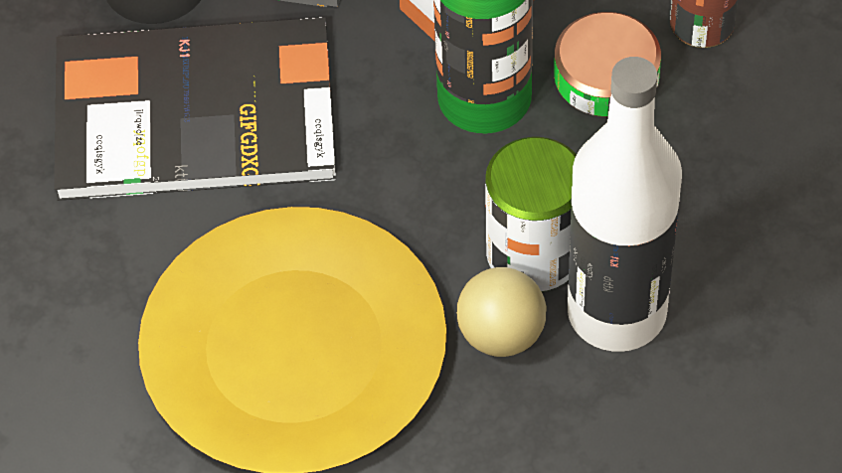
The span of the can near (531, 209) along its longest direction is 0.1 m.
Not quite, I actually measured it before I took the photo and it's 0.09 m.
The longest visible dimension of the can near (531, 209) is 0.09 m.
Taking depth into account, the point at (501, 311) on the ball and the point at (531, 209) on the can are 0.07 m apart.
